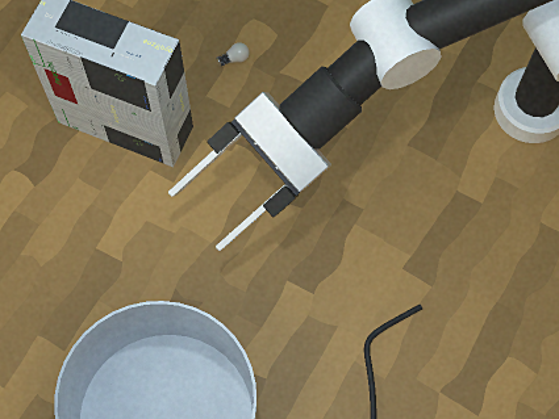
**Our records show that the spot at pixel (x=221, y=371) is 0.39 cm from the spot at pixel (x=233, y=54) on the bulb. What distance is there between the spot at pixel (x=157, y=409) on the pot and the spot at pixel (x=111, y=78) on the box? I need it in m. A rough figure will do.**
0.36 m.

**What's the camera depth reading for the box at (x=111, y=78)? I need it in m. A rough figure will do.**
1.08 m.

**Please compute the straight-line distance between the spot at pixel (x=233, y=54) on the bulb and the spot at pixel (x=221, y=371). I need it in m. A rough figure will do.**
Roughly 0.39 m. The 0.39 cm figure must have the wrong number or unit.

